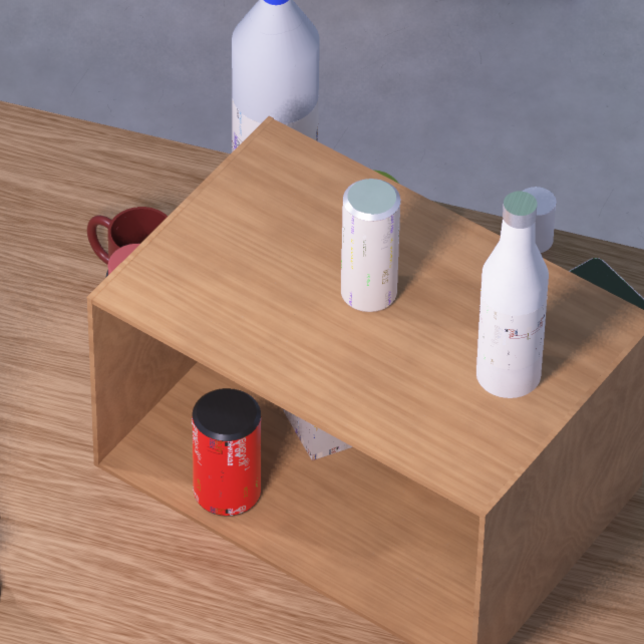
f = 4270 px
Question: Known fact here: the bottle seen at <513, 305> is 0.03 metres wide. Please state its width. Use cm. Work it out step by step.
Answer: Real size = 3.0 cm (your figure)
No estimate is needed, so the answer is 3.0 cm.
